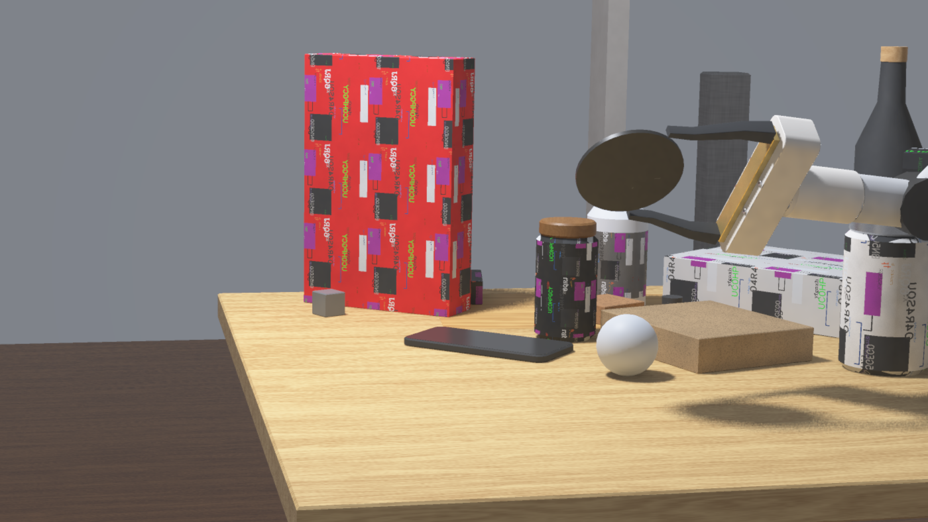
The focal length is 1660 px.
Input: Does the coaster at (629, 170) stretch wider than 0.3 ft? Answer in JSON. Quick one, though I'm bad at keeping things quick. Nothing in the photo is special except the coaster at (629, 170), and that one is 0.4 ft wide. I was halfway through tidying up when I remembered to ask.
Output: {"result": true}
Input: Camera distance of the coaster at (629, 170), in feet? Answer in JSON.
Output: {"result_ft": 6.1}
